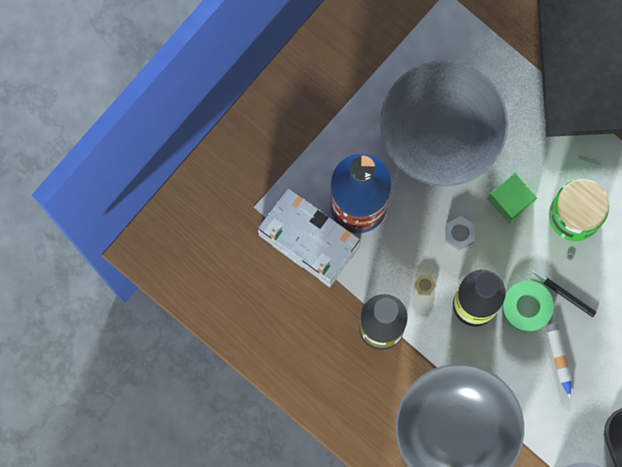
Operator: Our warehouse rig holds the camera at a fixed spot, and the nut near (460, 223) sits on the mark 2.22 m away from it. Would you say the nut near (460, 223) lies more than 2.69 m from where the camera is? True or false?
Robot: False.
